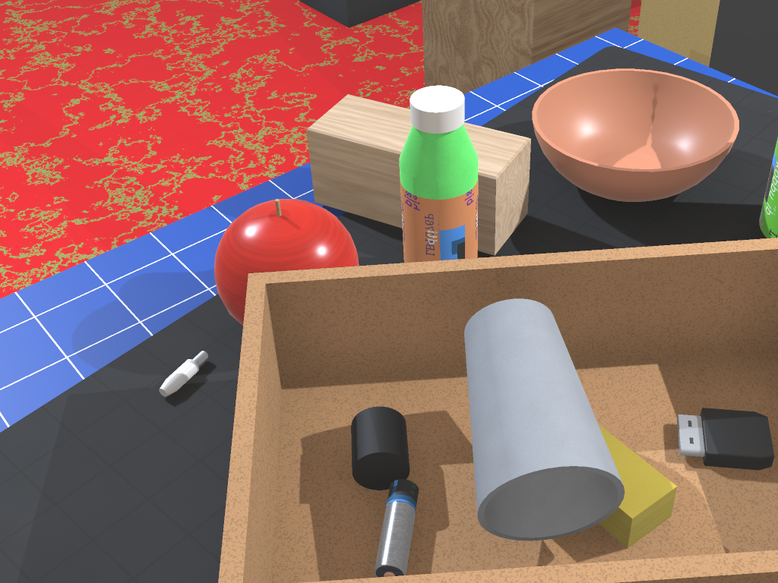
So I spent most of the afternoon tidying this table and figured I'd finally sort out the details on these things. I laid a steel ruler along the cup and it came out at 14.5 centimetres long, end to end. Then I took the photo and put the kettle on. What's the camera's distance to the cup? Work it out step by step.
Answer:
Physical size = 14.5 cm (given)
Edge pixels: (536, 301), (553, 538)
Size in the image = sqrt((553 - 536)^2 + (538 - 301)^2) = 238 px
Focal length: about 1020 px
Distance from the camera = focal length * physical size / size in the image = 1020 * 14.5 / 238 = 62.1 cm
